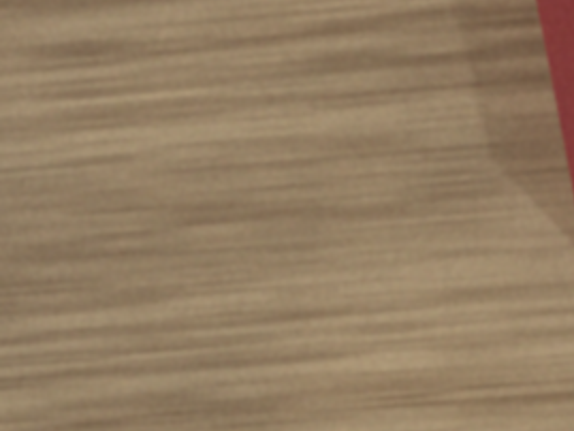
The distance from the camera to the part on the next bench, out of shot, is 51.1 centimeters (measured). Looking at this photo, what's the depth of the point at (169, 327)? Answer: Approximately 22.2 centimeters
